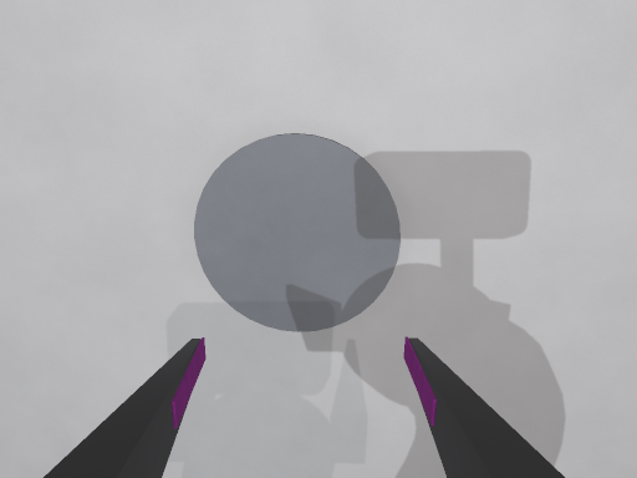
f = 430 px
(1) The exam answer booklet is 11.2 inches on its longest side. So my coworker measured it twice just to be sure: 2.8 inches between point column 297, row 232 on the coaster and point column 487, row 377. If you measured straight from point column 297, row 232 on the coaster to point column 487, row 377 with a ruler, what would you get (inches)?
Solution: Based on your figure, 2.8 inches.
